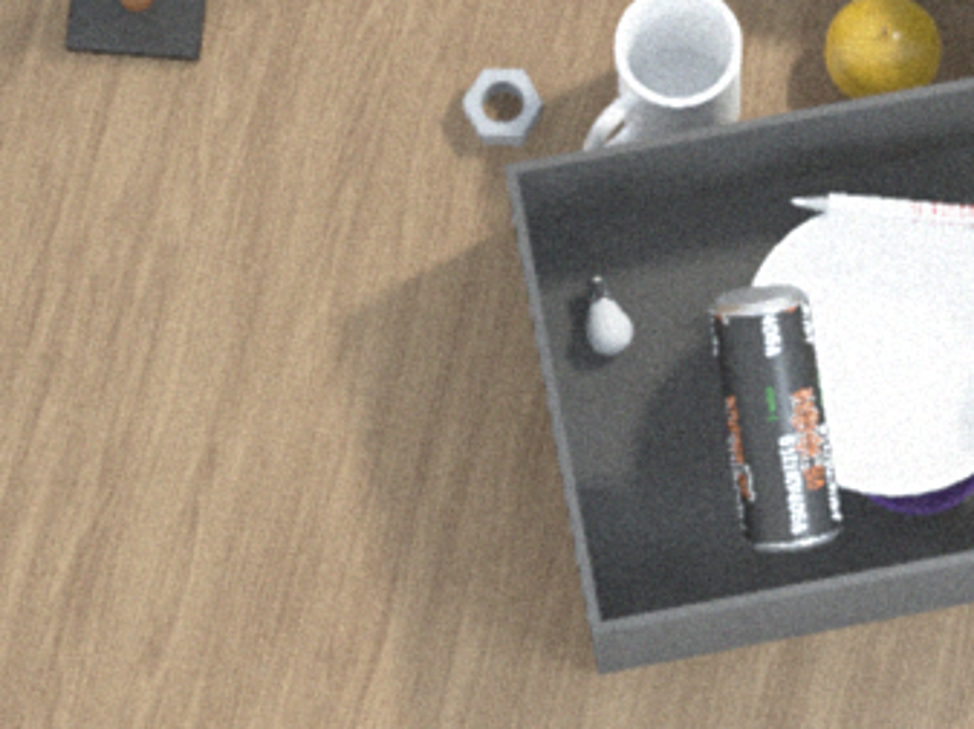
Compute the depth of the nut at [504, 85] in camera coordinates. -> 9.2 ft
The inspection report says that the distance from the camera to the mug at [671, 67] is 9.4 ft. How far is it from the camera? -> 9.4 ft
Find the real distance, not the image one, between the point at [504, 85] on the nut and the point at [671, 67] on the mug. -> 0.3 ft
